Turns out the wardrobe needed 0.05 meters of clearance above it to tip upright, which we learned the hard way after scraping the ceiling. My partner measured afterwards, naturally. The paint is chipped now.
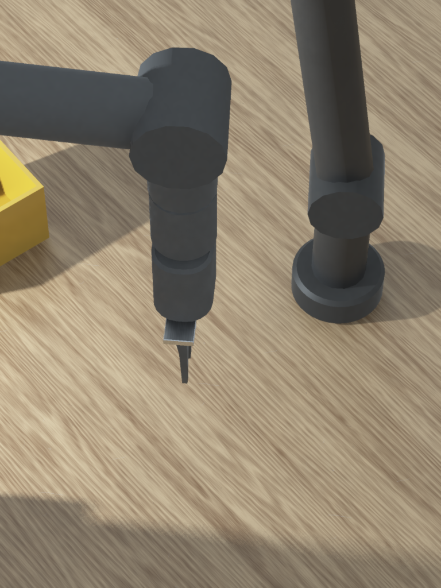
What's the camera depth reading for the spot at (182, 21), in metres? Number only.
2.04
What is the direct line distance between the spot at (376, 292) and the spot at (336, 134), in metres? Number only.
0.23
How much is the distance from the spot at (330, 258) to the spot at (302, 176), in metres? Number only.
0.18
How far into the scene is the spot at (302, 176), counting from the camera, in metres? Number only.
1.91
